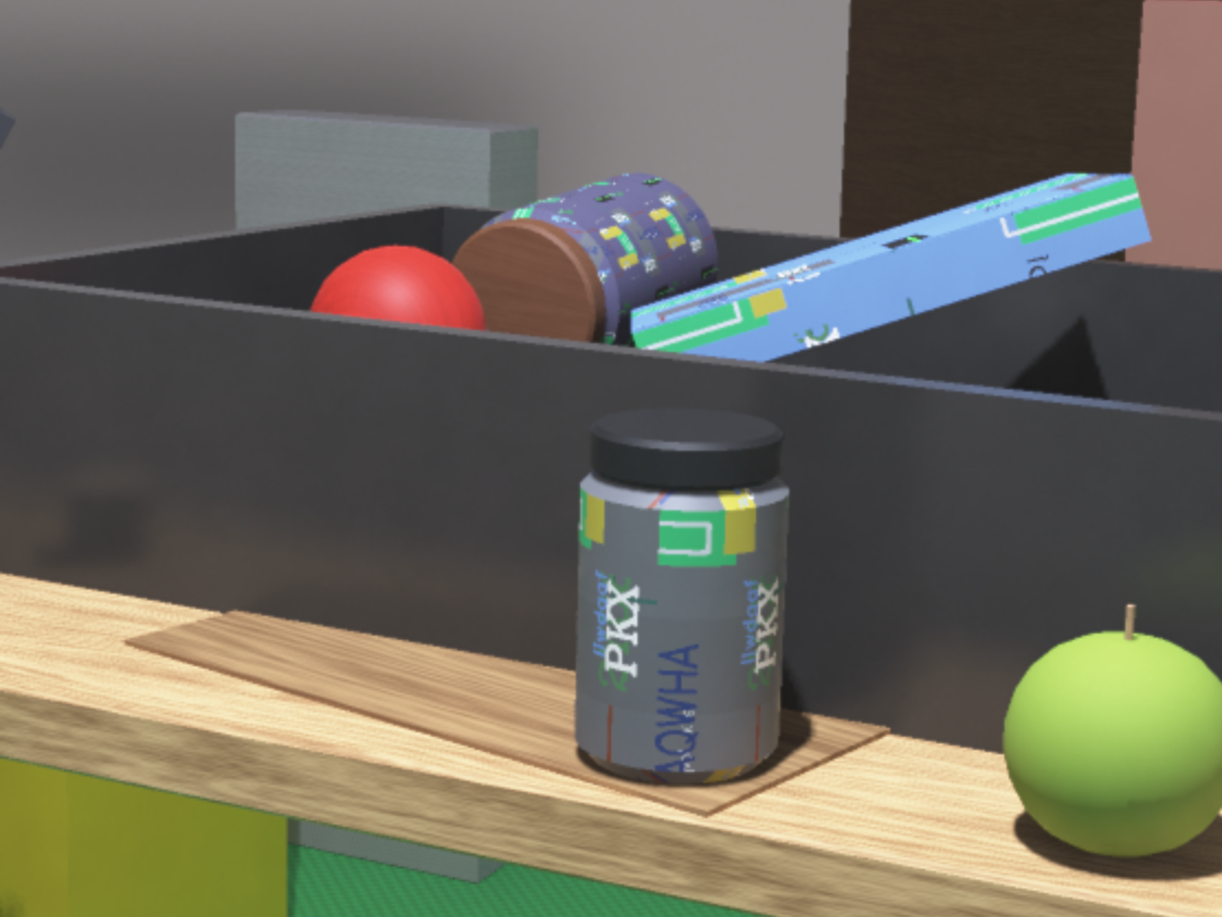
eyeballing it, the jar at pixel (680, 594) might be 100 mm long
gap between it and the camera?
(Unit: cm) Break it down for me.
Actual span ~ 11.7 cm
Edge pixels: (674, 782), (687, 411)
Span in the image = sqrt((687 - 674)**2 + (782 - 411)**2) = 371 px
Focal length ~ 2290 px
Distance = focal length * actual span / span in the image = 2290 * 11.7 / 371 = 72.2 cm
